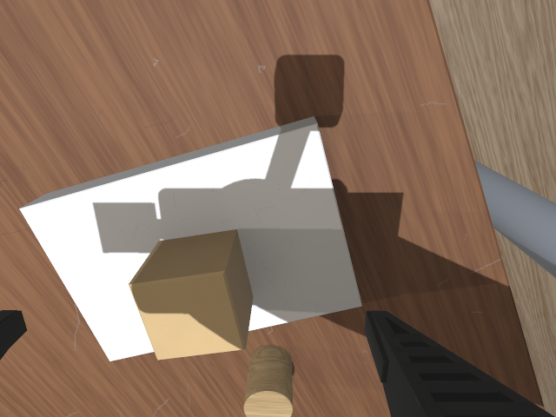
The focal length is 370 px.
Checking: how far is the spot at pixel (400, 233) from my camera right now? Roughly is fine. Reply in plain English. Roughly 0.25 meters.
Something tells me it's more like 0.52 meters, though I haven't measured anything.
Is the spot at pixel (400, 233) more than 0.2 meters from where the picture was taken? Yes
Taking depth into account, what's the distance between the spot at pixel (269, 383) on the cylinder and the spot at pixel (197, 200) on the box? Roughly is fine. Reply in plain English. 0.14 meters or so.
